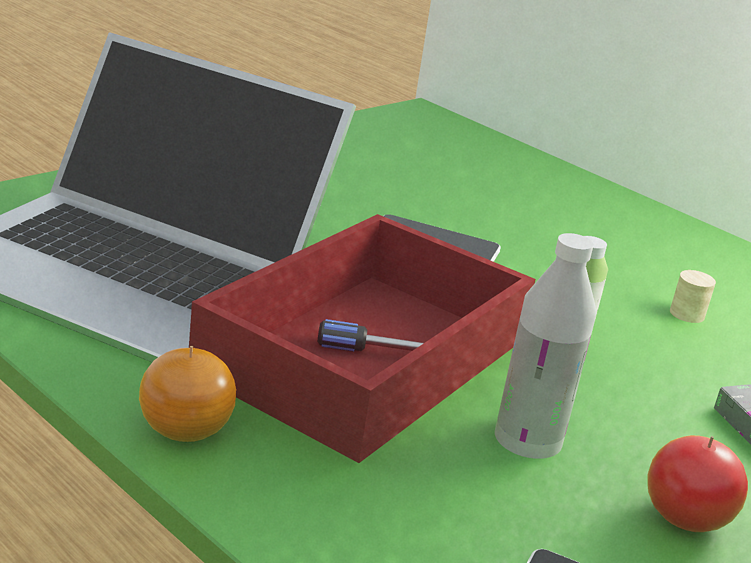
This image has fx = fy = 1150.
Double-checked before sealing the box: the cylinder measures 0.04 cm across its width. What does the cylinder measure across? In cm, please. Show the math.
0.04 cm can't be right, so I'll go by the picture.
Depth: about 130.3 cm
Endpoints: (675, 291), (709, 301)
Size in pixels = sqrt((709 - 675)^2 + (301 - 291)^2) = 35 px
True size = depth * size in pixels / focal length = 130.3 * 35 / 1150 = 4.0 cm
